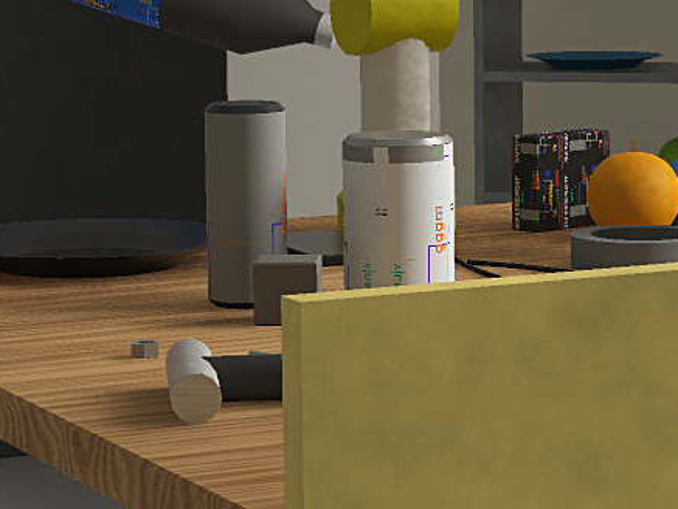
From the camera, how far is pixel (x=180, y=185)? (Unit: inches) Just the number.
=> 186
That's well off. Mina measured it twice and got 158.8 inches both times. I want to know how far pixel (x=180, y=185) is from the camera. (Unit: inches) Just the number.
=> 158.8
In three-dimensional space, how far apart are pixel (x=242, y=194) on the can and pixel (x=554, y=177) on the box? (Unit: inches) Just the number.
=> 15.2
